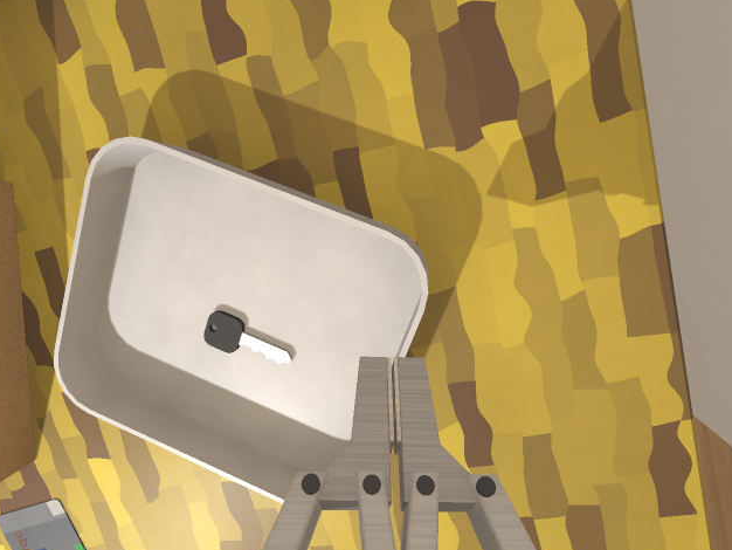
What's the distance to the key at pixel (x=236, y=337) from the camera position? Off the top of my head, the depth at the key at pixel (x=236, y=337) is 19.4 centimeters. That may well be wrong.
18.9 centimeters.
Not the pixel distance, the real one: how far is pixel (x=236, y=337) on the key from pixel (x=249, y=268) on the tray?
3.4 centimeters.
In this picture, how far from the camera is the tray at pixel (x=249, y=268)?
18.5 centimeters.
